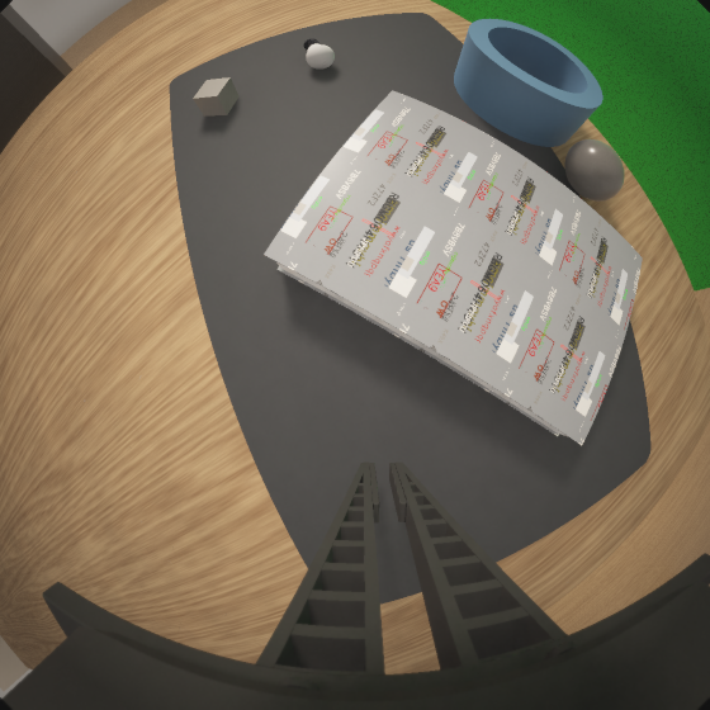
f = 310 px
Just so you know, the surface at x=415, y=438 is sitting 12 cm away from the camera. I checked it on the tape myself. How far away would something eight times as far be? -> 96 cm
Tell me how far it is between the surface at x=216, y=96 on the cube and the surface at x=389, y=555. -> 25 cm
